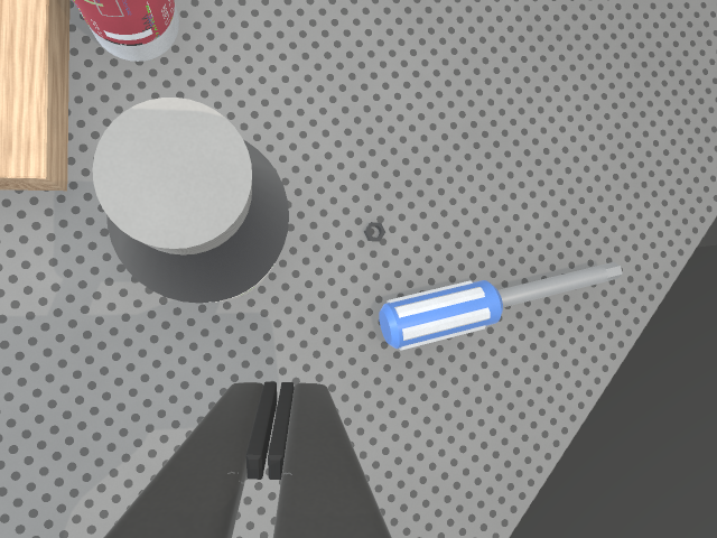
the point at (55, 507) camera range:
212 millimeters
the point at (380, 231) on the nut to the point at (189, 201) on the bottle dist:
171 millimeters
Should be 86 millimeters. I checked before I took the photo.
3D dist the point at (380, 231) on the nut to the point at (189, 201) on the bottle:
86 millimeters
